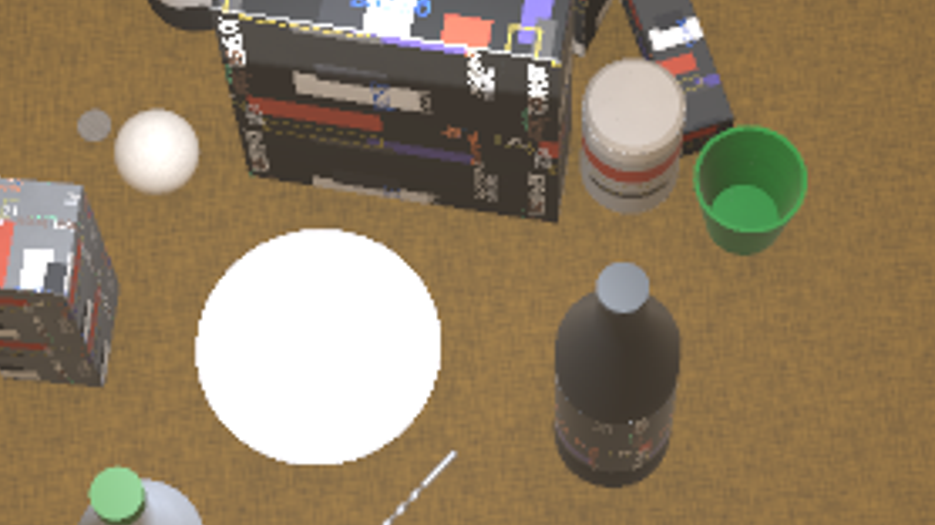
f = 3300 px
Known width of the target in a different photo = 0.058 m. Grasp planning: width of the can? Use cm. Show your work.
Distance from the camera ≈ 210.8 cm
Edge pixels: (583, 136), (681, 136)
Apparent size = 681 − 583 = 98 px
Real size = distance from the camera × apparent size / focal length = 210.8 × 98 / 3300 = 6.3 cm
